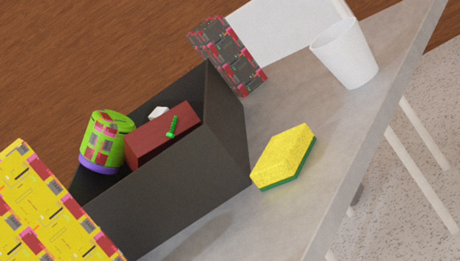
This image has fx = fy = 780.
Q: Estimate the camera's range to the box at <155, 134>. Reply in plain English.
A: It's roughly 139.1cm from the lens.
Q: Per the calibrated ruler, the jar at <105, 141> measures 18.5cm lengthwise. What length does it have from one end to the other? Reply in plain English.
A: Based on your figure, 18.5cm.
